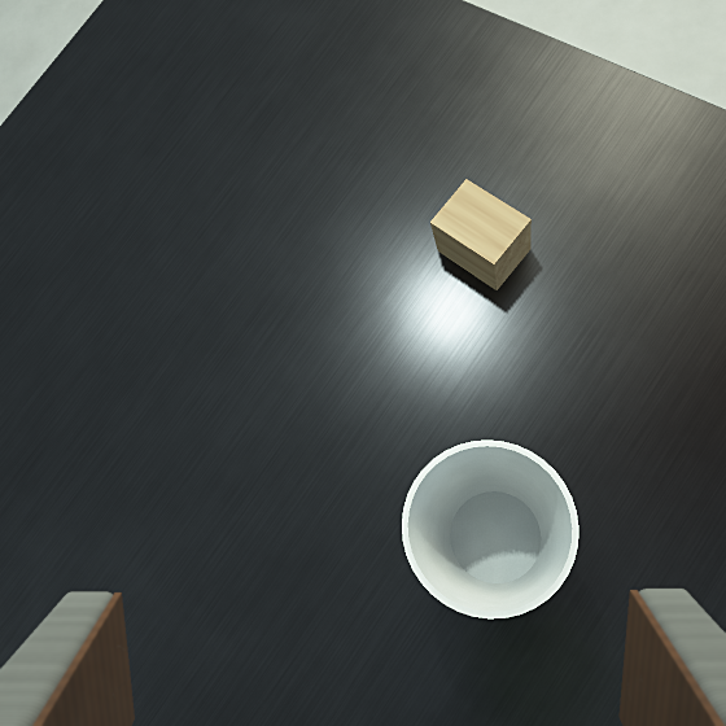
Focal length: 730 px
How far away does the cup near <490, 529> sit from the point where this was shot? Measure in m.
0.416
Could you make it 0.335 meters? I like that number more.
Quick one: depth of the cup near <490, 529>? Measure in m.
0.416
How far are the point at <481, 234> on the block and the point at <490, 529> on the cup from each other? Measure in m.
0.171
